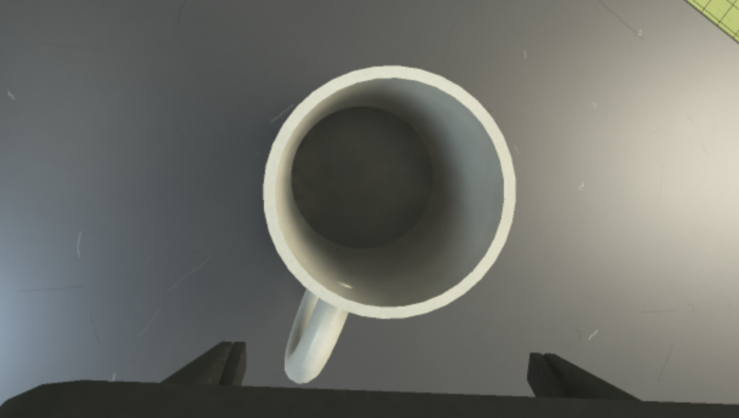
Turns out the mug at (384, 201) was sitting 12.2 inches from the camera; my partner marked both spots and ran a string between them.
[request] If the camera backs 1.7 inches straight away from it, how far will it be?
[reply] It works out to 13.9 inches.
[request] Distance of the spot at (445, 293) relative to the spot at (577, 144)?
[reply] It comes to 6.3 inches.
